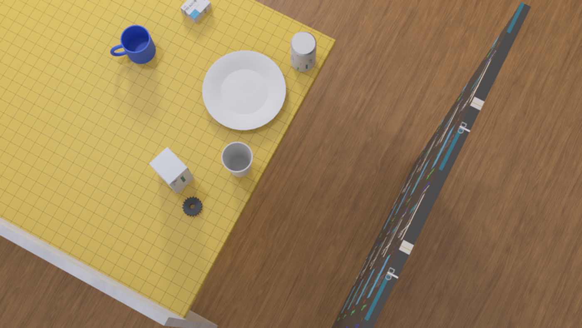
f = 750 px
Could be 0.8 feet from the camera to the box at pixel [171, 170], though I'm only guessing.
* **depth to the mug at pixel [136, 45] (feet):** 6.5
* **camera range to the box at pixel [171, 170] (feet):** 5.8
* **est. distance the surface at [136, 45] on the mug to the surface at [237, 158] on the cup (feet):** 1.4
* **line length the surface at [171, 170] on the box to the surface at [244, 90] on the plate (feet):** 1
